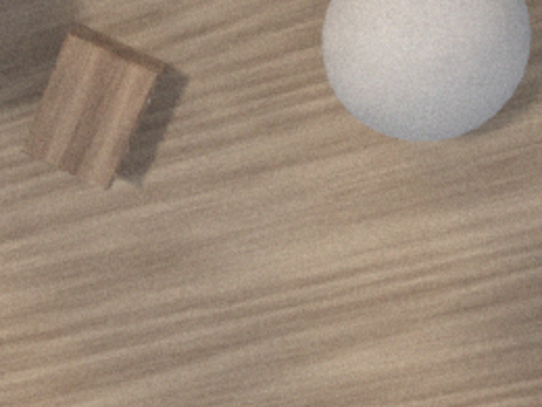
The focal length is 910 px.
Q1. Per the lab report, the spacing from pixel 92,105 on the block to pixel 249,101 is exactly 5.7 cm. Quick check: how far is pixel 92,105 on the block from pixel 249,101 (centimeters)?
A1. 5.7 cm

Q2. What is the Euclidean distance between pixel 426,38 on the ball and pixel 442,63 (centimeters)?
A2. about 0.8 cm

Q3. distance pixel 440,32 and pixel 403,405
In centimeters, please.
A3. about 16.8 cm

